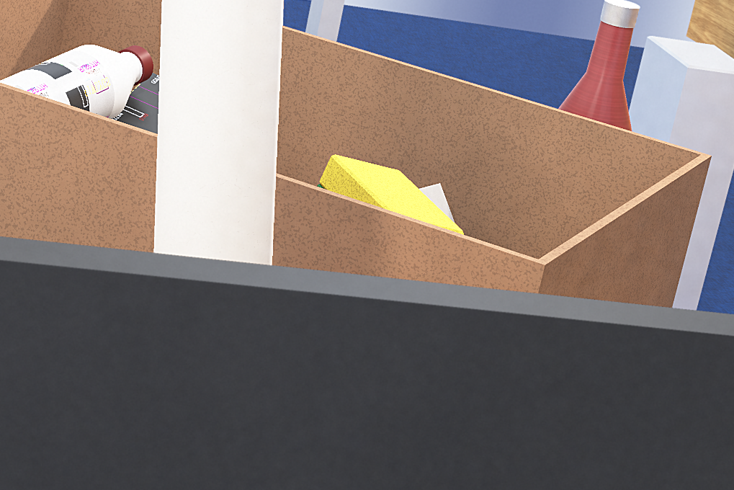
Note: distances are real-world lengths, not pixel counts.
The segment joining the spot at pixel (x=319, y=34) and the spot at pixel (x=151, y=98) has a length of 9.6 ft.
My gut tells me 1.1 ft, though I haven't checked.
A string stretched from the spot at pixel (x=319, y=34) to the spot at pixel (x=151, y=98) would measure 9.6 ft.
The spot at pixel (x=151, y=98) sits 5.8 ft from the camera.
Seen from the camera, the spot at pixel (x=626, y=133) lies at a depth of 5.8 ft.
